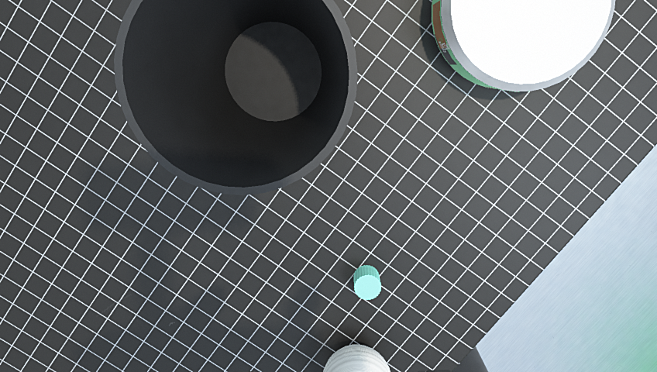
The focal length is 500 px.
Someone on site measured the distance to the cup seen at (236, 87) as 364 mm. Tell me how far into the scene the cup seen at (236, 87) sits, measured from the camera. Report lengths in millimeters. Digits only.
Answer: 364
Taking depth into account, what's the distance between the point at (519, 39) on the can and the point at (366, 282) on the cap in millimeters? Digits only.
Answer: 201
